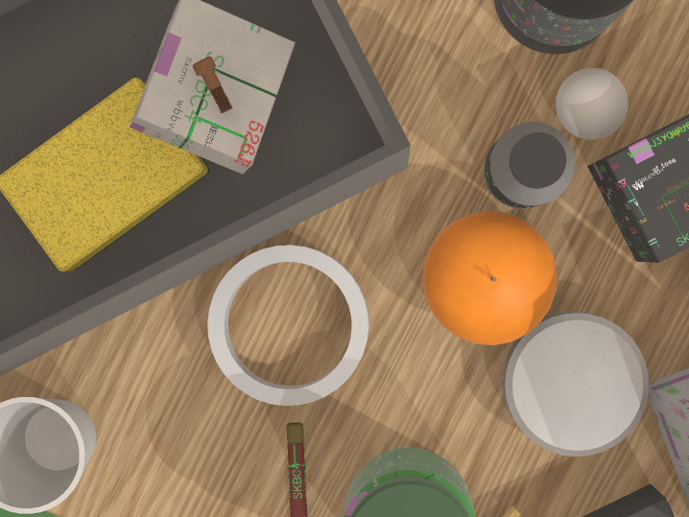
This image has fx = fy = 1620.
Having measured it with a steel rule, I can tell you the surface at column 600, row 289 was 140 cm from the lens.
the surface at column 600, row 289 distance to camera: 140 cm.
